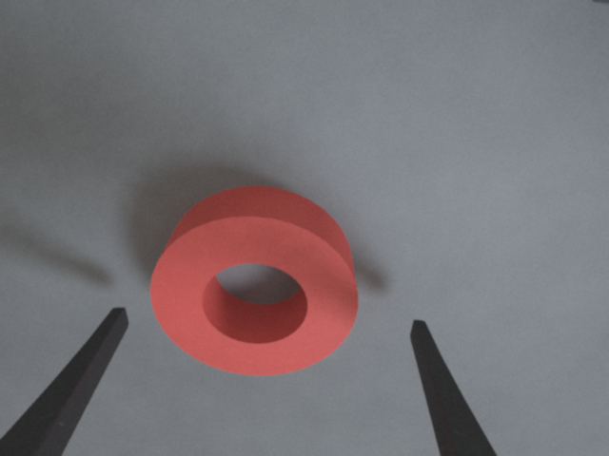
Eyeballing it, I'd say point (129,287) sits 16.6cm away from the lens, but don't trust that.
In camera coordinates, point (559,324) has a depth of 15.5cm.
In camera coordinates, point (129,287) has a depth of 14.7cm.
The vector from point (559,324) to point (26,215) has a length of 18.9cm.
